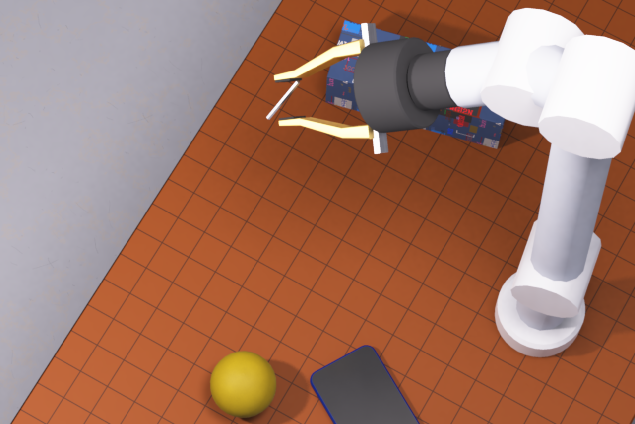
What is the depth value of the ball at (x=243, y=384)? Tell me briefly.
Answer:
The depth of the ball at (x=243, y=384) is 2.11 m.
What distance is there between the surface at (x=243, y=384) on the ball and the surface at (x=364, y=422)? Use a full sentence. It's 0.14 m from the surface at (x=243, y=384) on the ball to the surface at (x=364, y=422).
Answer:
Measured point to point, the surface at (x=243, y=384) on the ball and the surface at (x=364, y=422) are 0.14 m apart.
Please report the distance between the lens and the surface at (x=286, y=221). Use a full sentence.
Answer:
In camera coordinates, the surface at (x=286, y=221) has a depth of 2.3 m.
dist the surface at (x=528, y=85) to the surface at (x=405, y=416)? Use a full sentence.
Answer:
Taking depth into account, the surface at (x=528, y=85) and the surface at (x=405, y=416) are 0.54 m apart.
